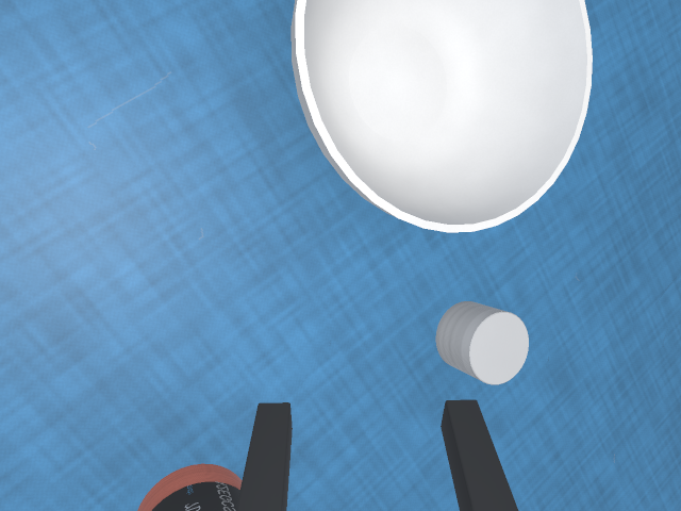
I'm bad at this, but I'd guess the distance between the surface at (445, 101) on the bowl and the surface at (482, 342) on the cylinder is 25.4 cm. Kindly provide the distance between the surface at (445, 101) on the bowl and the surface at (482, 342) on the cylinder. ~11.5 cm
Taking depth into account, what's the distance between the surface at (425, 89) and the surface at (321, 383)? ~14.6 cm
